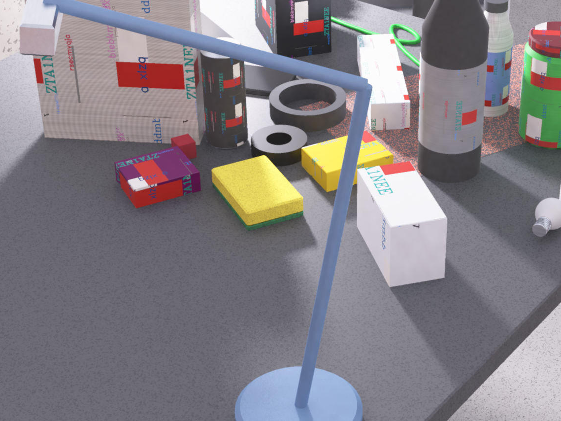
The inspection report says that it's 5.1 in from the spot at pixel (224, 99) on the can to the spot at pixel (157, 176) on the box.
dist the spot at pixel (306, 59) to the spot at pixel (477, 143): 14.5 in
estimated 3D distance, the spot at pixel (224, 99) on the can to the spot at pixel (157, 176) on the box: 5.1 in
